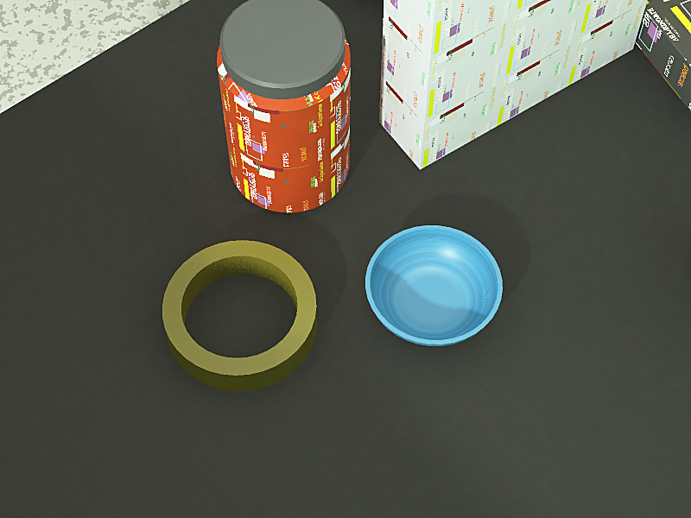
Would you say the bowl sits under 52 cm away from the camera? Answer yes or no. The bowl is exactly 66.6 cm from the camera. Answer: No.
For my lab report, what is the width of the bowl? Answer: 6.8 cm wide.
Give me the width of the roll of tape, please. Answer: 7.5 cm wide.
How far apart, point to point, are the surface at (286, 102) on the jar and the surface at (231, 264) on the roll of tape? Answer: Straight line: 9.8 cm.
